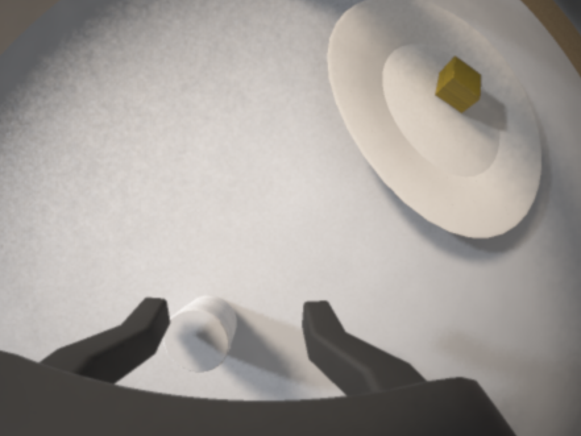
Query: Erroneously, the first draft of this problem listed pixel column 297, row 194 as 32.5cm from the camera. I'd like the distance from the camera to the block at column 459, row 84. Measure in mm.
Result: roughly 152 mm
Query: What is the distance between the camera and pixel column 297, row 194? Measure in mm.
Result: roughly 159 mm
